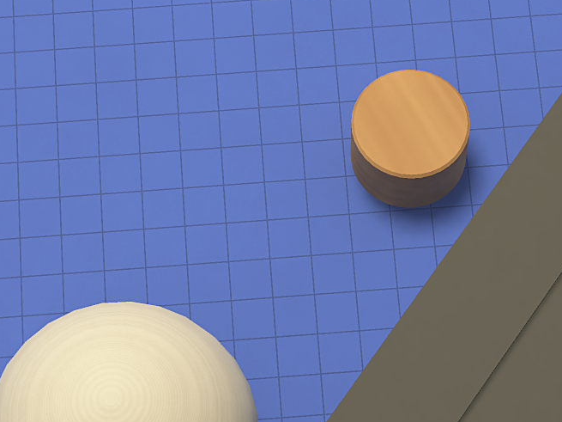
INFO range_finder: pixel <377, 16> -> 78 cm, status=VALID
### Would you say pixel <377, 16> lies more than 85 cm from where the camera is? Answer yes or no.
no

